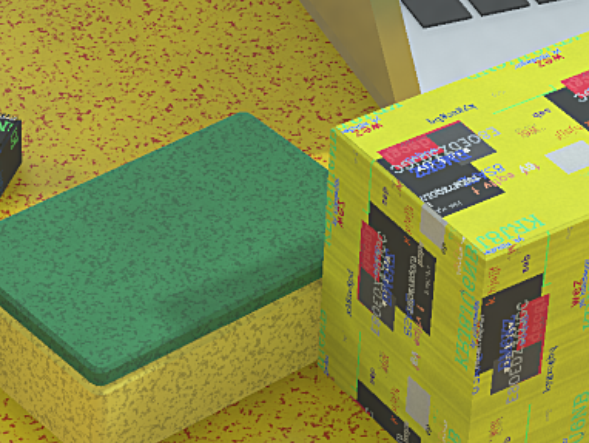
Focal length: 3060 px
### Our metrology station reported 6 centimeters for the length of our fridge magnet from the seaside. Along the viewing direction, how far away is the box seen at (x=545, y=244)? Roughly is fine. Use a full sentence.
The scene depth at the box seen at (x=545, y=244) is 72 centimeters.

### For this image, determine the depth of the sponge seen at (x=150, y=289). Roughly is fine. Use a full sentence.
Measured from the camera, the sponge seen at (x=150, y=289) is 76 centimeters away.

